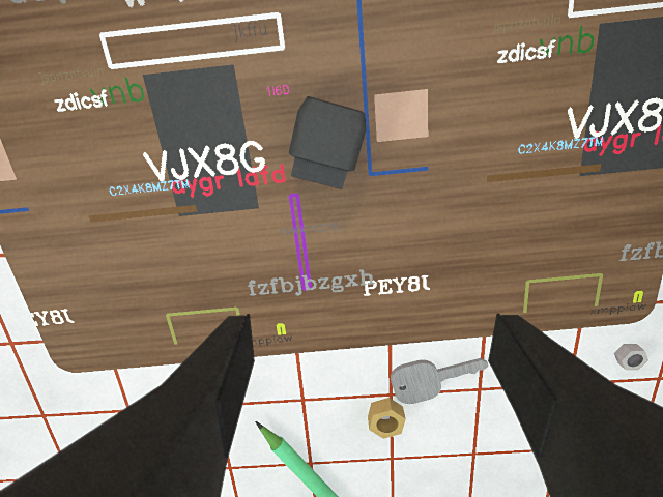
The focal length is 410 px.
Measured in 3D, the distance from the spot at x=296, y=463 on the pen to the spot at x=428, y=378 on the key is 0.097 meters.
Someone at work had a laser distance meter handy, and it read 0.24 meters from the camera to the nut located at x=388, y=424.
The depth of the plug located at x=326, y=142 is 0.164 meters.
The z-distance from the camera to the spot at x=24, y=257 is 0.201 meters.
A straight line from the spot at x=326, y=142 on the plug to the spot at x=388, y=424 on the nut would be 0.168 meters long.
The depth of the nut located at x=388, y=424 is 0.24 meters.
